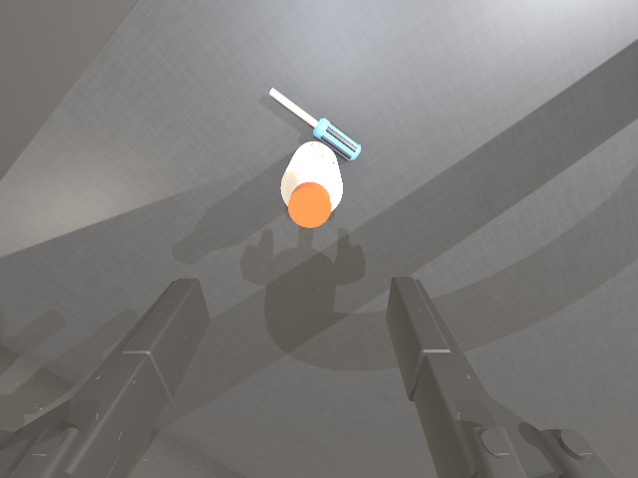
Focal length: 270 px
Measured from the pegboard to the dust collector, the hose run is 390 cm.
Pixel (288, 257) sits 37 cm from the camera.
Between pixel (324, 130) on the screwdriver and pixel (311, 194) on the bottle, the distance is 12 cm.
